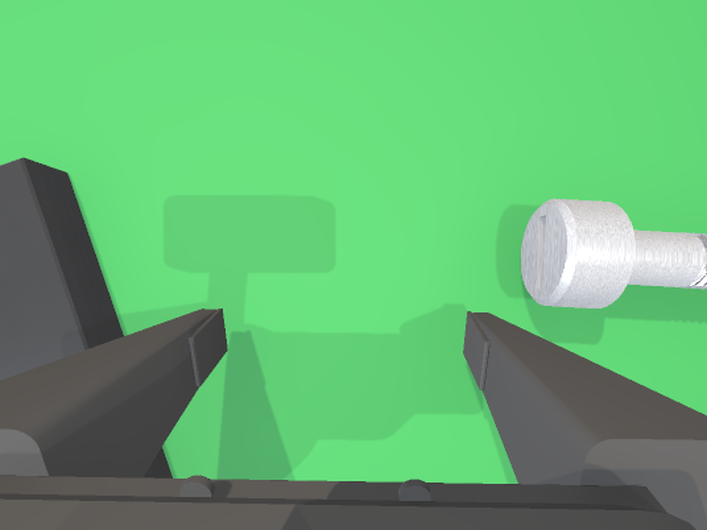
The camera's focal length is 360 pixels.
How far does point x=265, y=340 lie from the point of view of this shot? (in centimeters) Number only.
14.7
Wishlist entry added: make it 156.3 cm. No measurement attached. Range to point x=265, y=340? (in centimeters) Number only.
14.7
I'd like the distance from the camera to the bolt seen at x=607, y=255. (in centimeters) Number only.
10.5
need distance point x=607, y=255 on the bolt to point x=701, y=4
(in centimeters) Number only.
13.1
